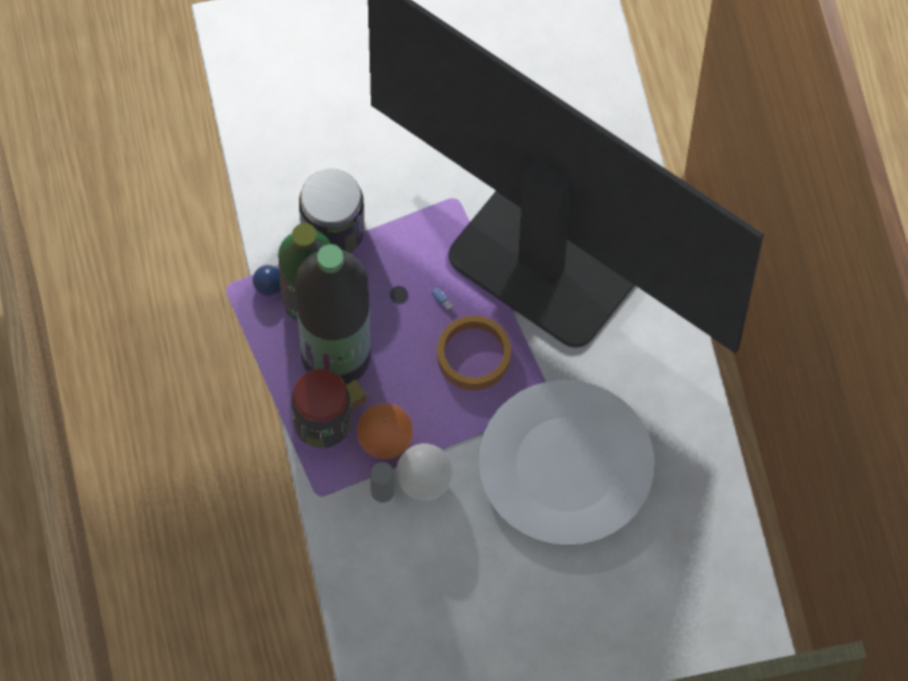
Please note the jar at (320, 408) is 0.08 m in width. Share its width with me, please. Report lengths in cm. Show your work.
True size ≈ 8.0 cm (your figure)
There's nothing to calculate: the width is 8.0 cm.
